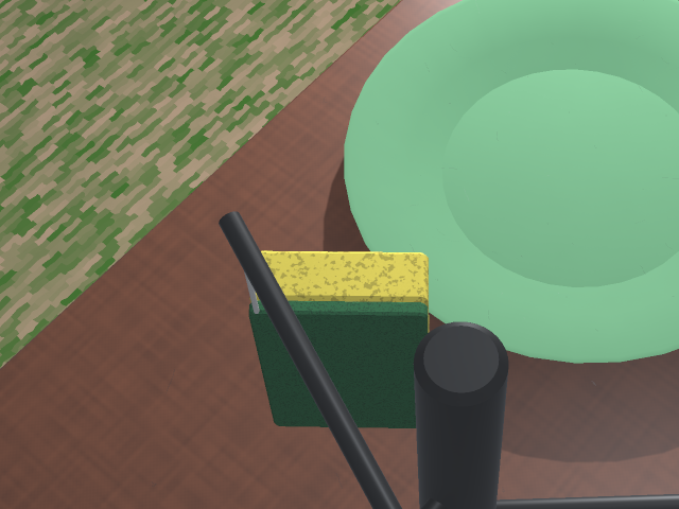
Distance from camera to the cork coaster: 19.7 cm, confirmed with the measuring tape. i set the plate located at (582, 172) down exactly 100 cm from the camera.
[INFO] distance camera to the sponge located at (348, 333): 71.2 cm
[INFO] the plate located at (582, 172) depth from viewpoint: 100 cm
